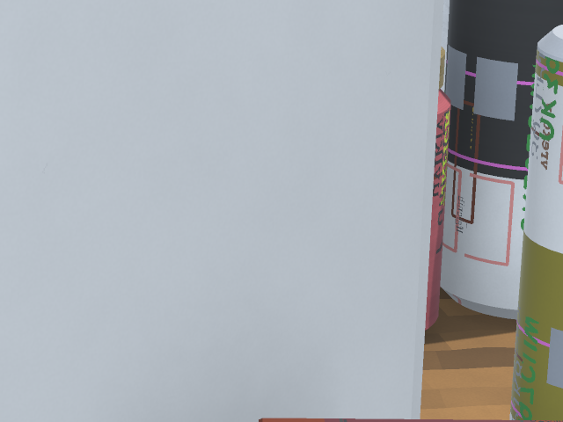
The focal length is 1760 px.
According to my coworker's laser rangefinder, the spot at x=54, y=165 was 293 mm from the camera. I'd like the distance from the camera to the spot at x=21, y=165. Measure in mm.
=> 289 mm
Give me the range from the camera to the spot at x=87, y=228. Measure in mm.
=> 301 mm
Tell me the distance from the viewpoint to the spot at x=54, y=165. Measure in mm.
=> 293 mm
